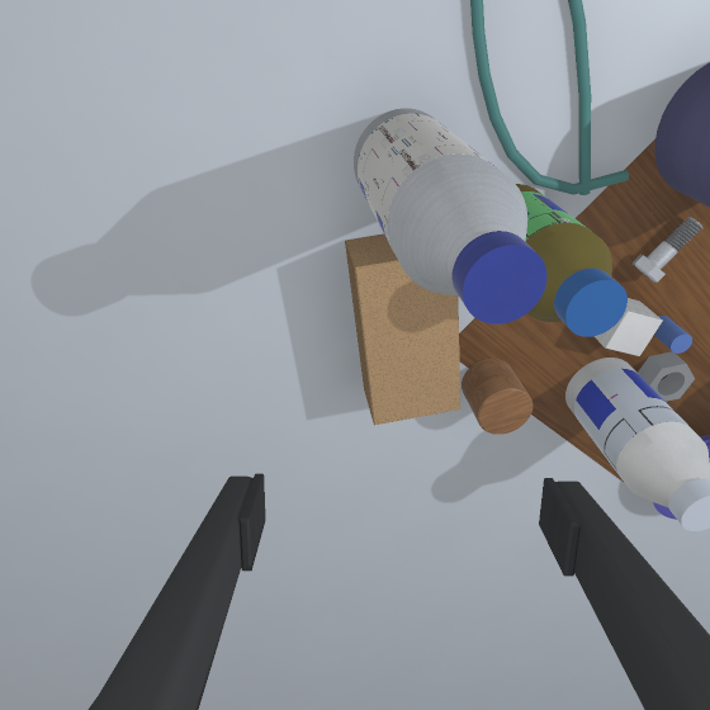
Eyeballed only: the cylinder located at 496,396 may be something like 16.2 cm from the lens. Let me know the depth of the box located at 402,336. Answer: I'd say 36.1 cm.
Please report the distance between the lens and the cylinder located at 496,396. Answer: 40 cm from the camera.
